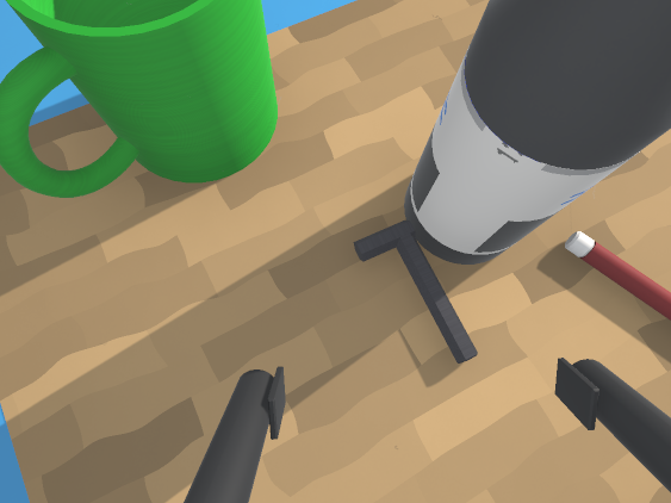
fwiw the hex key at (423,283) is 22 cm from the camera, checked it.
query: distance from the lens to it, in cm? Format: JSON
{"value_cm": 22}
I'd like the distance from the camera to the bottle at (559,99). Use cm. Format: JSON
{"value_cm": 11.2}
